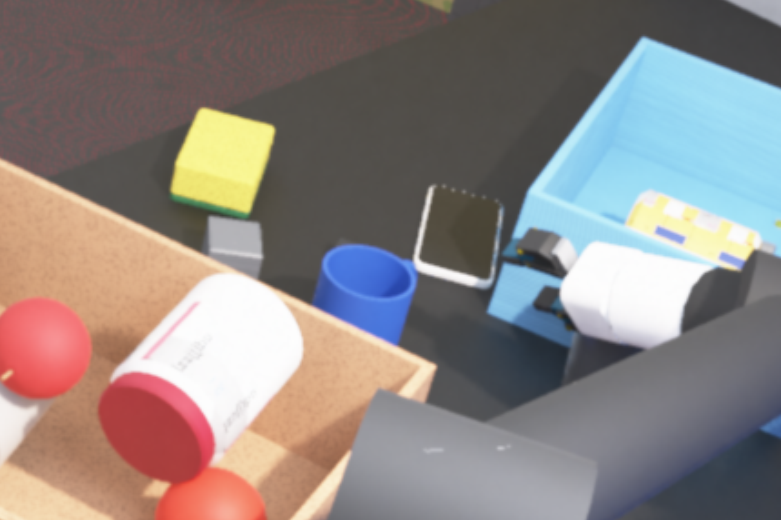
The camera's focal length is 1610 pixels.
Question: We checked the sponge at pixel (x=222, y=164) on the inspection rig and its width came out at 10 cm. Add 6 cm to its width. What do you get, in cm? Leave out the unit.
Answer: 16

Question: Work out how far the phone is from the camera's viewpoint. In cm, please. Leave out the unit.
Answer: 199.3

